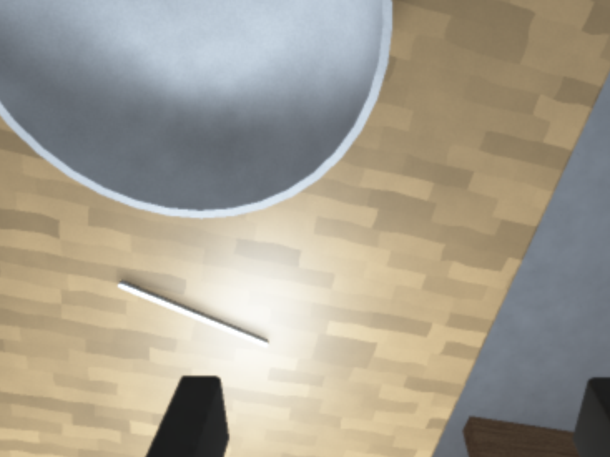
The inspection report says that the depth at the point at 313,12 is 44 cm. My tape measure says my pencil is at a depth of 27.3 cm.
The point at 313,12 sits 44 cm from the camera.
